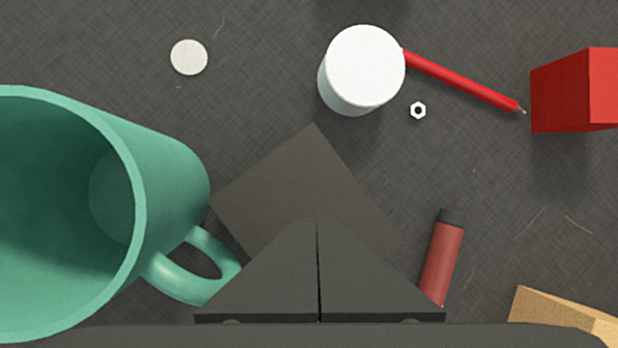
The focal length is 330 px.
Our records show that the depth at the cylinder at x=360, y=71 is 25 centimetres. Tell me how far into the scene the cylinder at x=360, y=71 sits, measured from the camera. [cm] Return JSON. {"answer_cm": 25}
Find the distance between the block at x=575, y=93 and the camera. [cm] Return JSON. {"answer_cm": 26.9}
